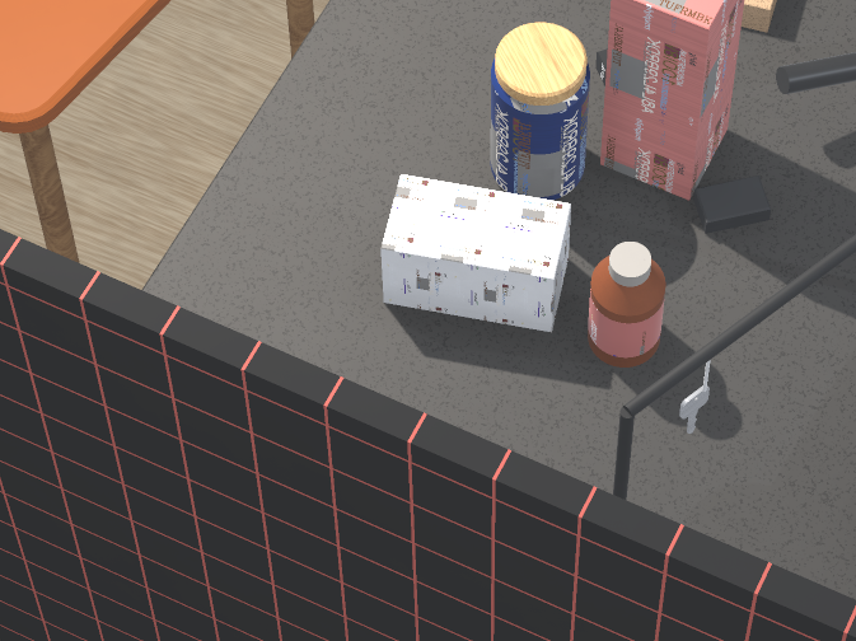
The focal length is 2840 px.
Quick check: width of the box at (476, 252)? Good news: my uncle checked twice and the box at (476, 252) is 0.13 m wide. 0.13 m
